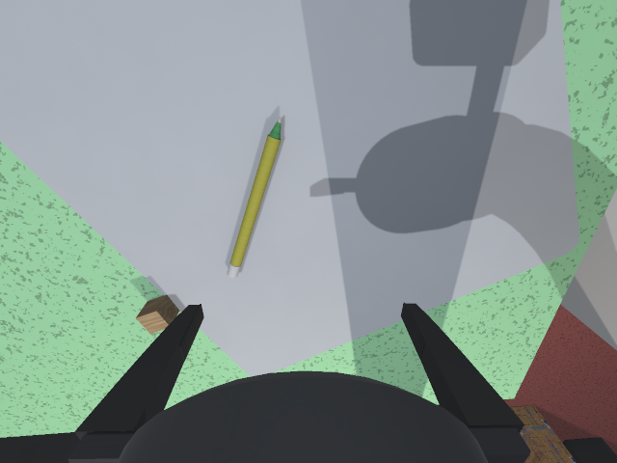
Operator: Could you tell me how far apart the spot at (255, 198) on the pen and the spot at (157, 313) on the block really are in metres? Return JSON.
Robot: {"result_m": 0.138}
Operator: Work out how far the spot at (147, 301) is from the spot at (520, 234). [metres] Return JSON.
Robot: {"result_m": 0.348}
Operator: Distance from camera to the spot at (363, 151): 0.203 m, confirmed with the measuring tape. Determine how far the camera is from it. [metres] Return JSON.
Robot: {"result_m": 0.203}
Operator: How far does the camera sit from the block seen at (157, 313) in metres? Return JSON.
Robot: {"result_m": 0.24}
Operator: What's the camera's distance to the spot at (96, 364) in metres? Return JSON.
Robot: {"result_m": 0.301}
